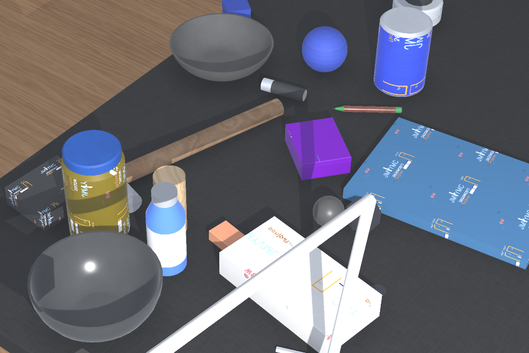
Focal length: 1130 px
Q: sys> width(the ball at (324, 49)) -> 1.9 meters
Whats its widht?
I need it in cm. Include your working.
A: 1.9 meters can't be right, so I'll go by the picture.
Depth ≈ 163.7 cm
Opposite edges: (302, 49), (347, 49)
Apparent span = 347 − 302 = 45 px
Actual span = depth × apparent span ÷ focal length = 163.7 × 45 ÷ 1130 = 6.5 cm
